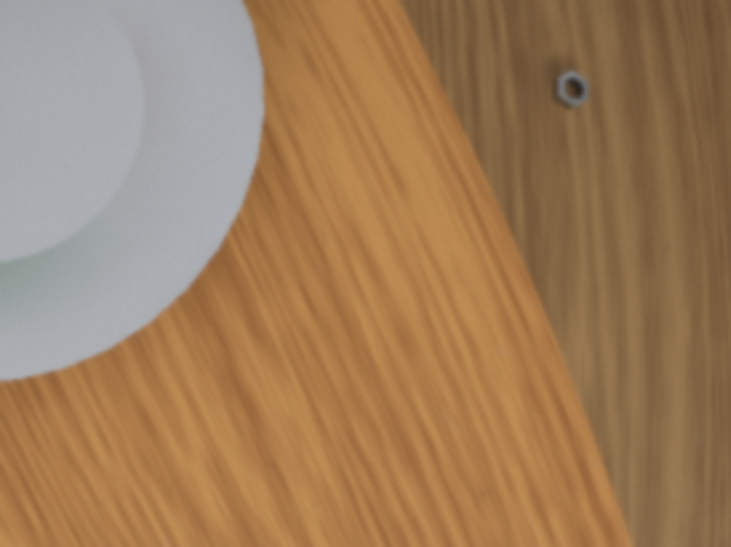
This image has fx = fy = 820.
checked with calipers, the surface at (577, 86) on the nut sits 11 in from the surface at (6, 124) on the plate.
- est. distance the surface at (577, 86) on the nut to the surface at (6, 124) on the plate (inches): 11
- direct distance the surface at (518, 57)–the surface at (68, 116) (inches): 8.8
